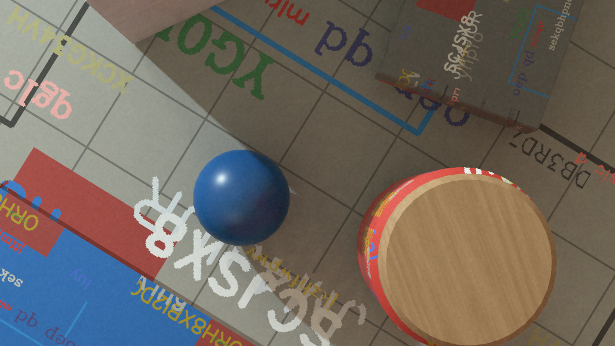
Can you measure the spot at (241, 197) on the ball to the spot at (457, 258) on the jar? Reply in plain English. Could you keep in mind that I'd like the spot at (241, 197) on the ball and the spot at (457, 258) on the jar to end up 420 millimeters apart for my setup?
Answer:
Just about 122 millimeters.
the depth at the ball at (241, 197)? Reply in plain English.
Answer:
That's 514 millimeters.
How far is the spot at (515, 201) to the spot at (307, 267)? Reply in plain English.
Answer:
Roughly 153 millimeters.
